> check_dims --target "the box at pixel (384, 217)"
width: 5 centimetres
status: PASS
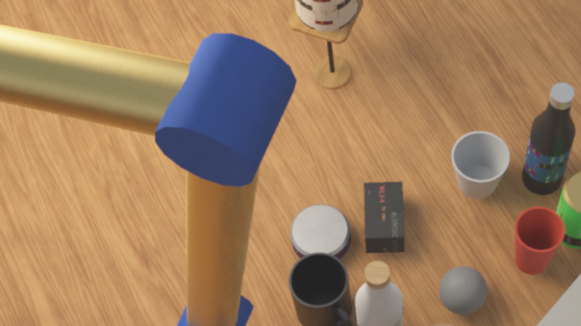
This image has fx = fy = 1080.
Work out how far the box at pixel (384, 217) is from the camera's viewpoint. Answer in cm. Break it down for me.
Real size = 5.0 cm (given)
Endpoints: (365, 217), (403, 216)
Size in the image = √((403 − 365)² + (217 − 216)²) = 38 px
Depth = focal length × real size / size in the image = 1080 × 5.0 / 38 = 142.1 cm
